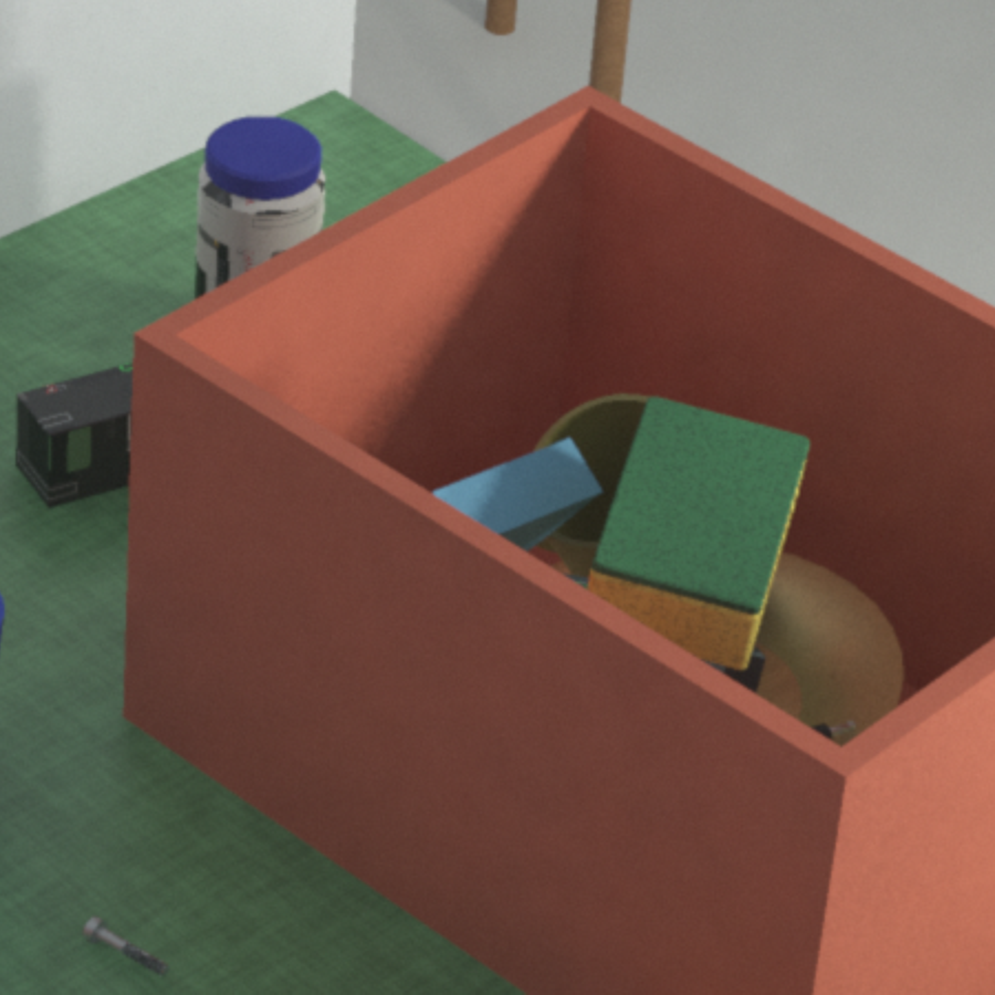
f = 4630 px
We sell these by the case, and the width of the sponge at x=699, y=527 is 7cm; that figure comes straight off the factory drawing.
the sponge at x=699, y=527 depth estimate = 188cm.
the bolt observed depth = 193cm.
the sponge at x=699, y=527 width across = 7cm.
